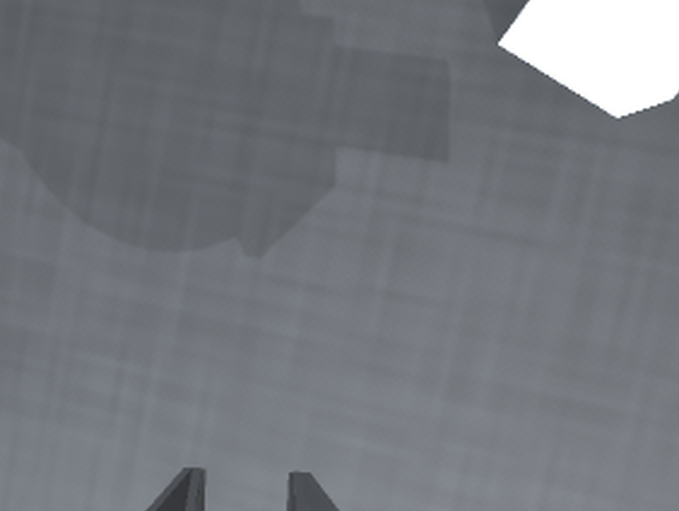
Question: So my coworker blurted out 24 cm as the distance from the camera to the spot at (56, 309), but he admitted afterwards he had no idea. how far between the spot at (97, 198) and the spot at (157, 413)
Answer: Estimated: 6.1 cm.

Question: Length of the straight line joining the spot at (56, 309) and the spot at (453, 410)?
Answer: I get 11 cm.

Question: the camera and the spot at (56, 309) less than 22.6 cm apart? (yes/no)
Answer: yes

